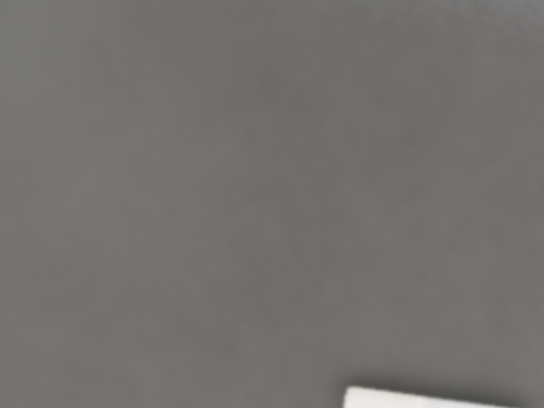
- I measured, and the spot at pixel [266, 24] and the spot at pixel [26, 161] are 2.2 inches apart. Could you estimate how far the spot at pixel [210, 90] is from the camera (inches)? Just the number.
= 10.1
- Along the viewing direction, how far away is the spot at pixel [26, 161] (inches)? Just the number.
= 10.3
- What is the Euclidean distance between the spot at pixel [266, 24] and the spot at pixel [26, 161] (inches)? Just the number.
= 2.2
